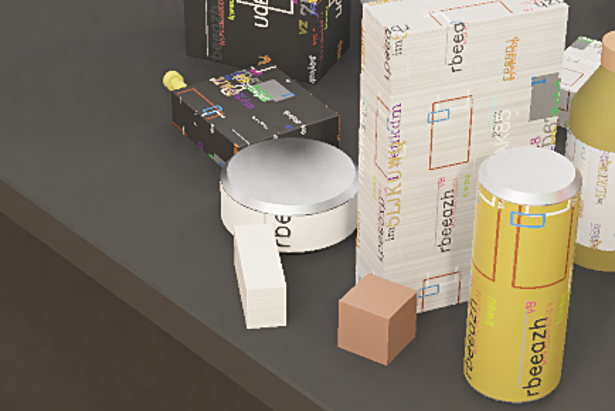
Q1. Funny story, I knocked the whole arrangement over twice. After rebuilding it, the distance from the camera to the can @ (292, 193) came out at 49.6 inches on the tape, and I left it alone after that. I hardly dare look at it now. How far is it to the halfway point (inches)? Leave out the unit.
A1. 24.8

